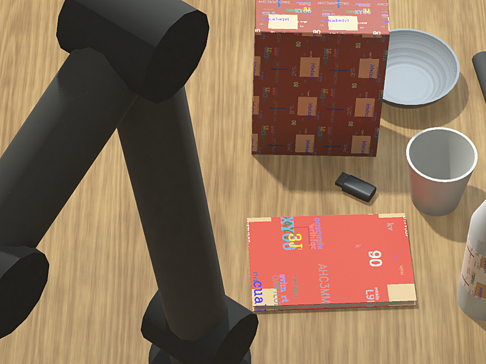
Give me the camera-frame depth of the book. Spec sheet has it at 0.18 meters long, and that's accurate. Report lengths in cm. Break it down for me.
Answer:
Physical span ≈ 18.0 cm, as given
Edge pixels: (250, 264), (411, 259)
Span in pixels = √((411 − 250)² + (264 − 259)²) = 161 px
Focal length ≈ 1880 px
Distance = focal length × physical span ÷ span in pixels = 1880 × 18.0 ÷ 161 = 210.2 cm
